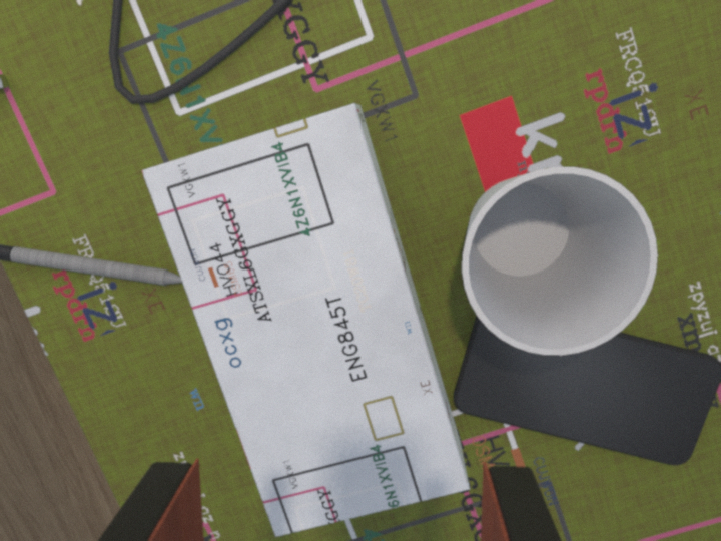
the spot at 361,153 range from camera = 14.1 inches
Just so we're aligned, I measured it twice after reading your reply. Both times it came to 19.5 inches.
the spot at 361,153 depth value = 19.5 inches
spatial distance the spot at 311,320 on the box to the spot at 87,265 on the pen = 8.6 inches
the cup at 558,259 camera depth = 22.8 inches
